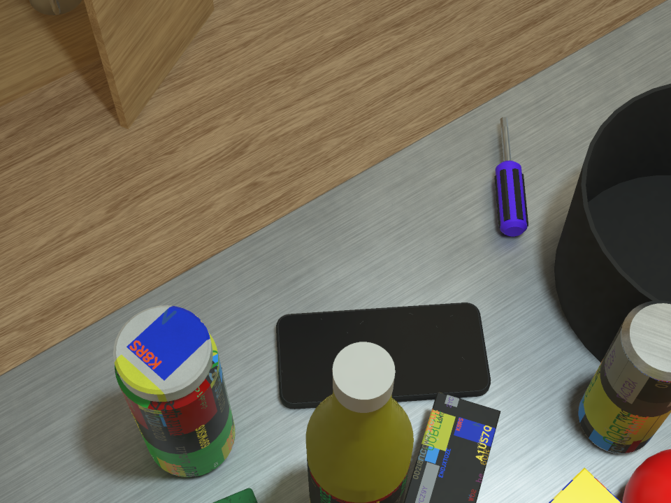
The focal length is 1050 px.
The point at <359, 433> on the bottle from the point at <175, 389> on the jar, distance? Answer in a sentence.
The 3D distance between the point at <359, 433> on the bottle and the point at <175, 389> on the jar comes to 4.6 inches.
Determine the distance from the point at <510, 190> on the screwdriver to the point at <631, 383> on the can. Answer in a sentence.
The point at <510, 190> on the screwdriver and the point at <631, 383> on the can are 8.7 inches apart.
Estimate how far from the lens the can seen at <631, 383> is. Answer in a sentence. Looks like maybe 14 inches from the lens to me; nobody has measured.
The camera is separated from the can seen at <631, 383> by 24.7 inches.
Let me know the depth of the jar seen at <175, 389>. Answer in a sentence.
The jar seen at <175, 389> has a depth from the camera of 23.1 inches.
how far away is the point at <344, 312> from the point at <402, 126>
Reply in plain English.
Straight-line distance, the point at <402, 126> to the point at <344, 312>: 35.2 inches.
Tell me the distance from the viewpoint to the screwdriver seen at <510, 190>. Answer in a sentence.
The camera is separated from the screwdriver seen at <510, 190> by 31.6 inches.
